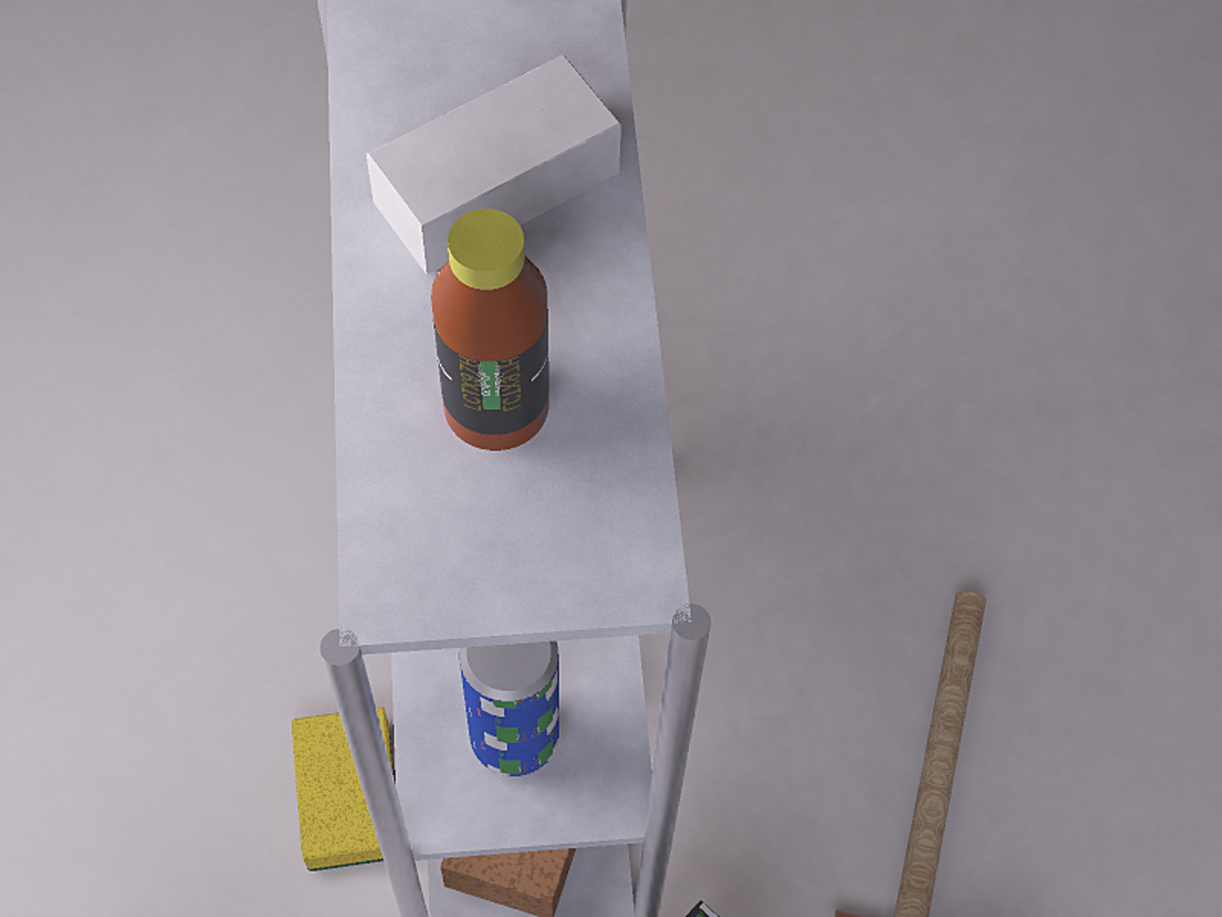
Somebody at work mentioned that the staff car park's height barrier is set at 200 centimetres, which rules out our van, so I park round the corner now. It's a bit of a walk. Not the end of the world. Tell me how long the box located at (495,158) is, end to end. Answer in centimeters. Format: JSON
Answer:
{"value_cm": 11.6}
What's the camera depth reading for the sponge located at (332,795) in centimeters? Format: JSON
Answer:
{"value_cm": 140.5}
